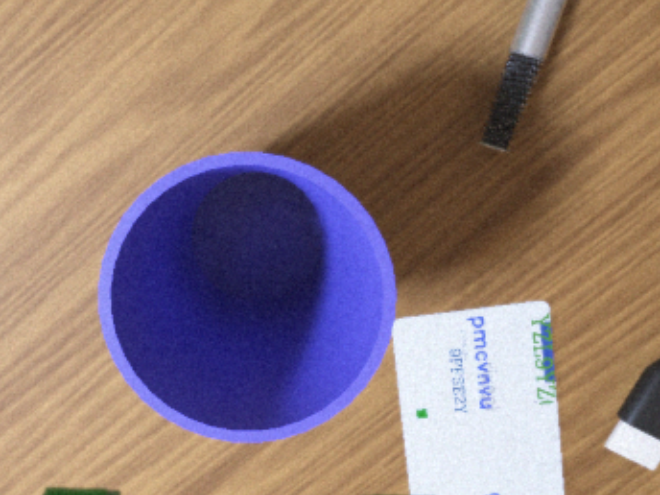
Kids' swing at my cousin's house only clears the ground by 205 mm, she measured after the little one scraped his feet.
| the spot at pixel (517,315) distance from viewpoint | 342 mm |
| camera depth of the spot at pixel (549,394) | 348 mm |
